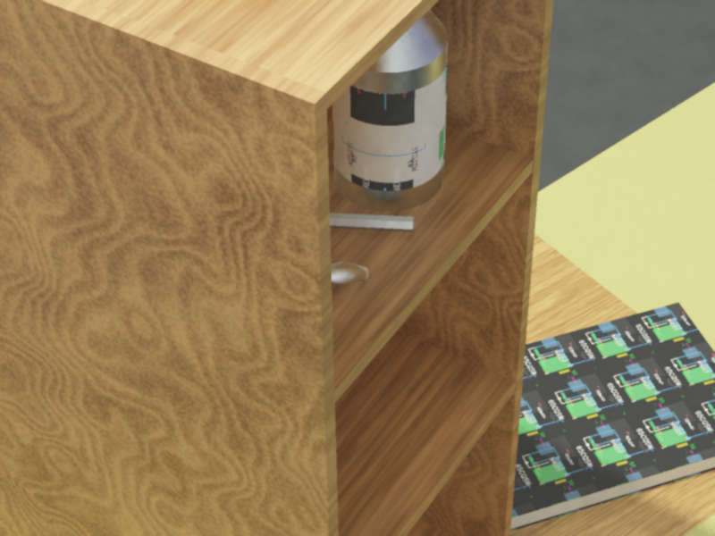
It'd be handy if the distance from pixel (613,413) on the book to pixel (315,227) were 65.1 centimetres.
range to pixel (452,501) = 124.6 centimetres.
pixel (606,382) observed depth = 137.1 centimetres.
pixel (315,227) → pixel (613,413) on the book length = 62.1 centimetres.
